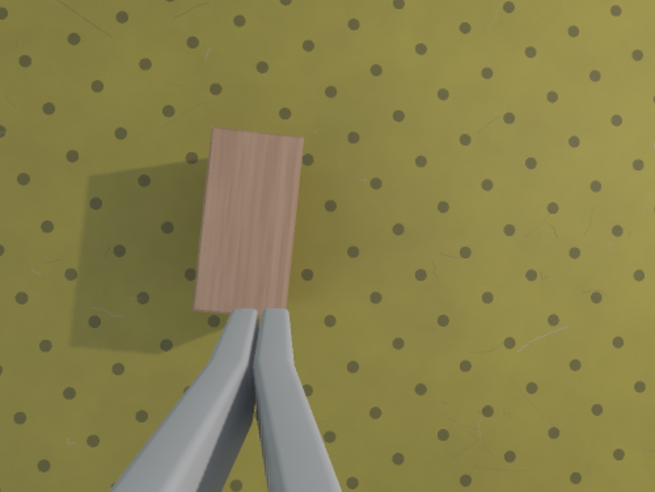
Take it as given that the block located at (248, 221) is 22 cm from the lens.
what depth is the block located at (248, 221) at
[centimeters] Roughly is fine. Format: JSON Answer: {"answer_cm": 22}
